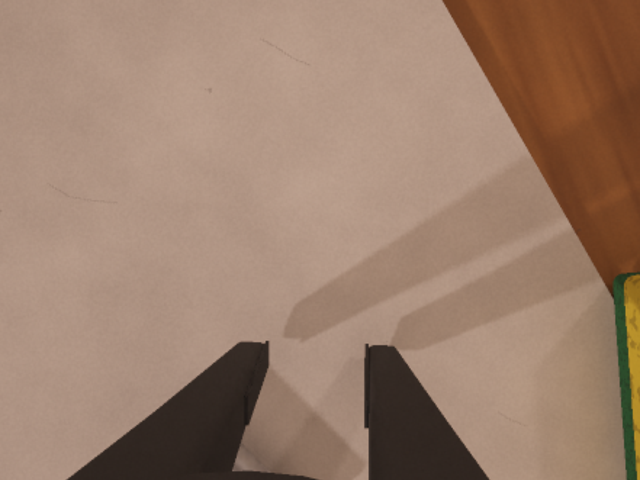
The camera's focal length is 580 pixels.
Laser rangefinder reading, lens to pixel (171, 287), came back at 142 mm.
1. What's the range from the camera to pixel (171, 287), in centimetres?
14.2
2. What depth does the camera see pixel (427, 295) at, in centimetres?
13.5
